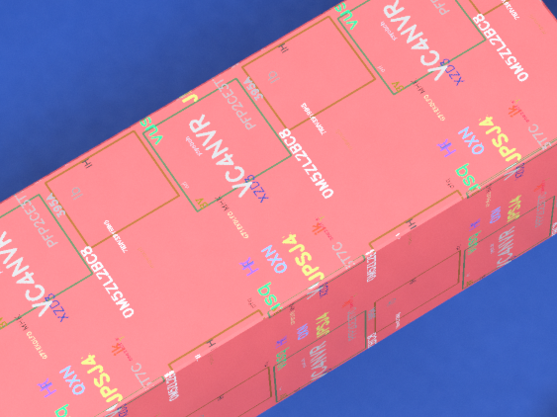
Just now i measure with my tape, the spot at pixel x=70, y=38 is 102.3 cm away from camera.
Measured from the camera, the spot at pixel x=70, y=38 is 102.3 cm away.
